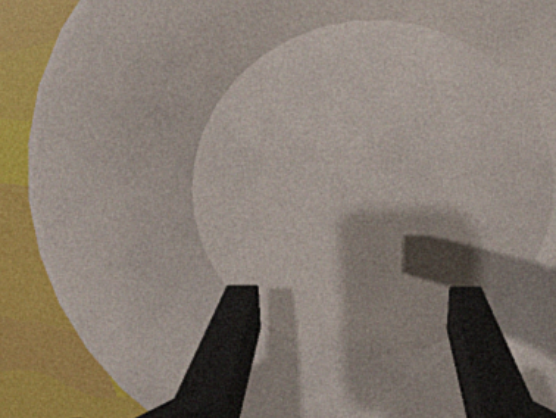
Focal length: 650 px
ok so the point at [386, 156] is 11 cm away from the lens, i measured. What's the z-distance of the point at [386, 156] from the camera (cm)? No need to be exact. 11
